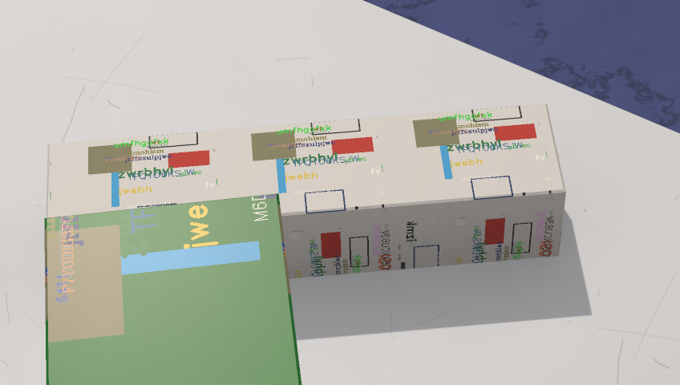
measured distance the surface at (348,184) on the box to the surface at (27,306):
13.4 centimeters
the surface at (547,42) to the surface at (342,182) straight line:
142.6 centimeters
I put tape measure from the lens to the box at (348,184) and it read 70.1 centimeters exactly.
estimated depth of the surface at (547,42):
217.1 centimeters
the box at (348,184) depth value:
70.1 centimeters
